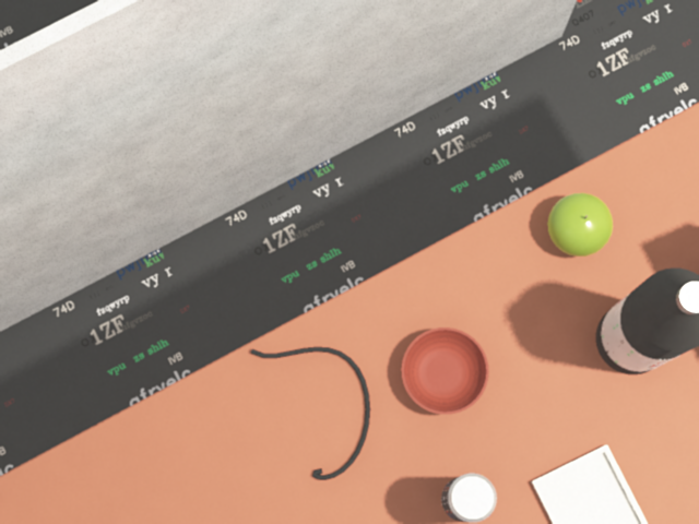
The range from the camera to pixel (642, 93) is 248 cm.
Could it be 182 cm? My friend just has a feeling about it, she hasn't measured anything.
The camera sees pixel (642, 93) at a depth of 248 cm.
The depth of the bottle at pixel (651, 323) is 135 cm.
